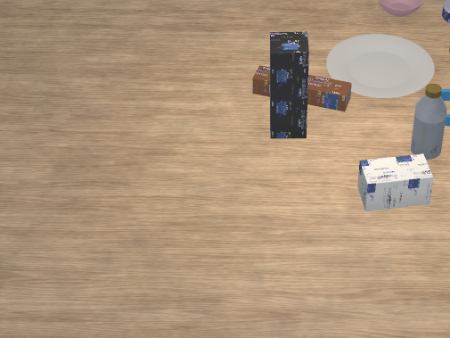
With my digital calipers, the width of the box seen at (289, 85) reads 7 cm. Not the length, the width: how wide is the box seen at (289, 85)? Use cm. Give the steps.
Real size: about 7.0 cm, as given
There's nothing to calculate: the width is 7.0 cm.
